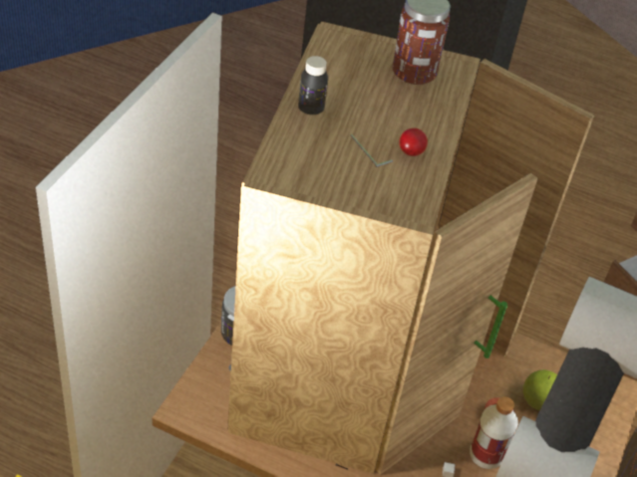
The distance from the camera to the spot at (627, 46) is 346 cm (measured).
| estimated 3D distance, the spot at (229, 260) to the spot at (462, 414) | 114 cm |
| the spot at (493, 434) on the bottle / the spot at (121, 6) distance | 208 cm |
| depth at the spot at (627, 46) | 346 cm |
